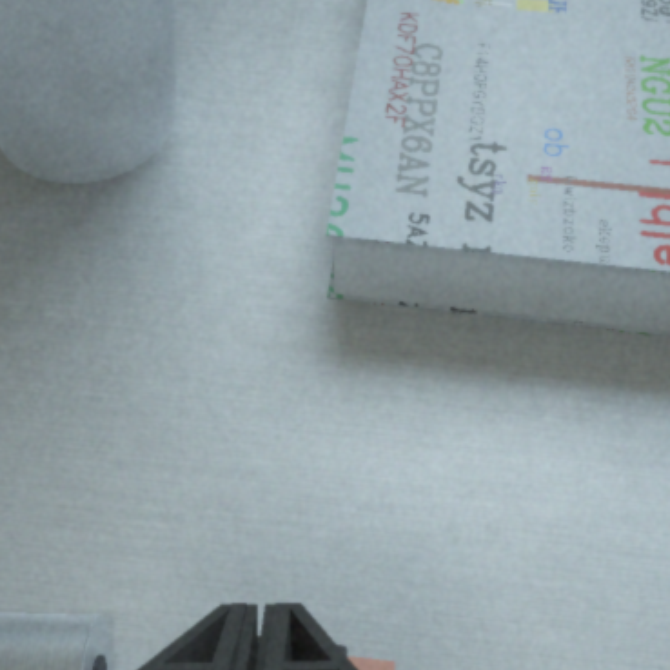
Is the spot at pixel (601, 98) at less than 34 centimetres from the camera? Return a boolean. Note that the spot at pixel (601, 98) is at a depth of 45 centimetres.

false

